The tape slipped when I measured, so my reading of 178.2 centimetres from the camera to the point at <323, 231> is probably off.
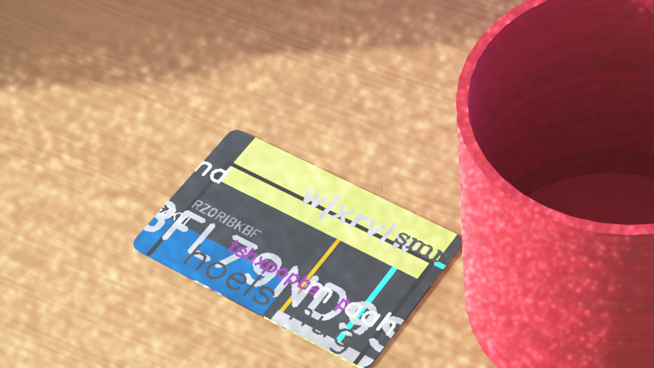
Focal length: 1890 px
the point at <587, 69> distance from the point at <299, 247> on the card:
10.2 centimetres
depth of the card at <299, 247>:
56.4 centimetres
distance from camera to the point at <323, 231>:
56.7 centimetres
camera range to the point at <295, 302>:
55.2 centimetres
